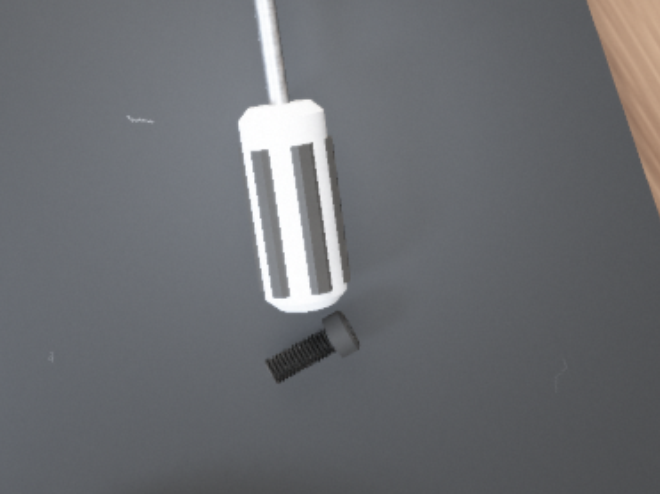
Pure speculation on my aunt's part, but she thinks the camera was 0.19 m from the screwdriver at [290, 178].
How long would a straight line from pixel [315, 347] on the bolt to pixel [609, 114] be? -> About 0.103 m
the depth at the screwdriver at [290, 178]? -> About 0.208 m
